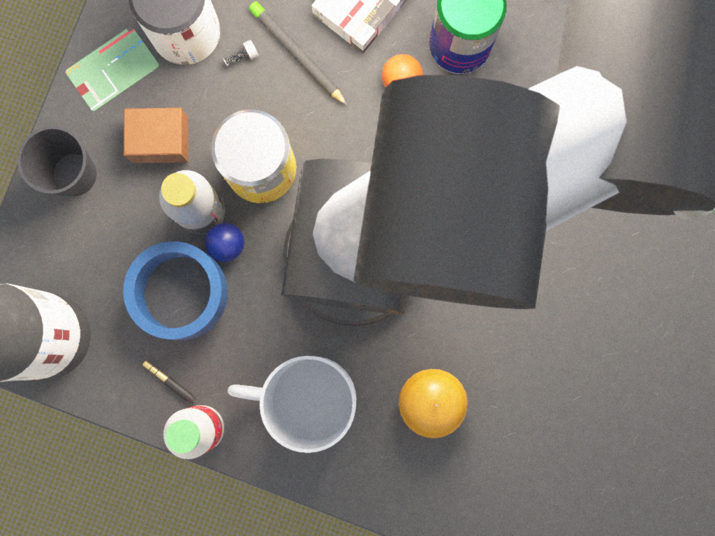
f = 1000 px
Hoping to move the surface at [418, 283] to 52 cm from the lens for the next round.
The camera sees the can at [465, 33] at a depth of 94 cm.
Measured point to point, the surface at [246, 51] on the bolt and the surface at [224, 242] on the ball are 21 cm apart.
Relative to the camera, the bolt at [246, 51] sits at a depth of 105 cm.
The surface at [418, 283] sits 55 cm from the camera.
